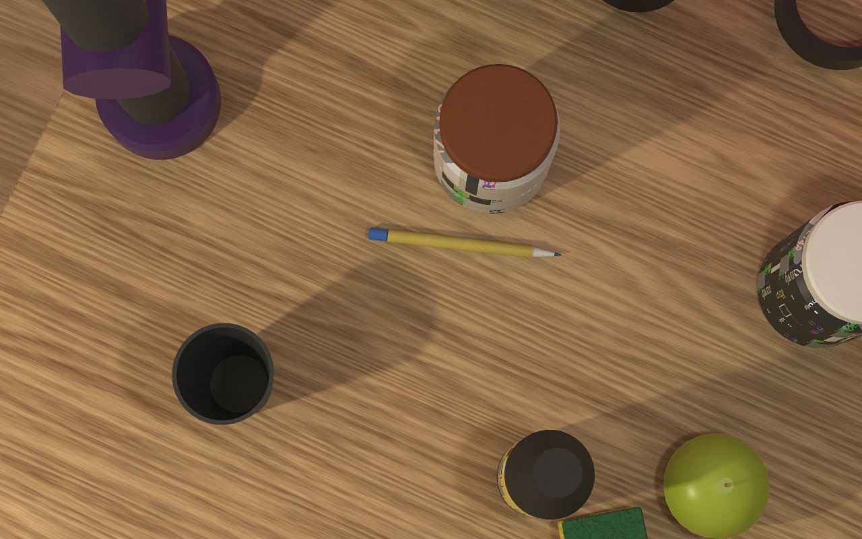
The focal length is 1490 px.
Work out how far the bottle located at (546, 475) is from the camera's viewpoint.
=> ~90.5 cm.
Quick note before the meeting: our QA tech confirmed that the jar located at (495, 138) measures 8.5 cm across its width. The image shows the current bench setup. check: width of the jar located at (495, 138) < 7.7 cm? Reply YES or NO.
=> NO.
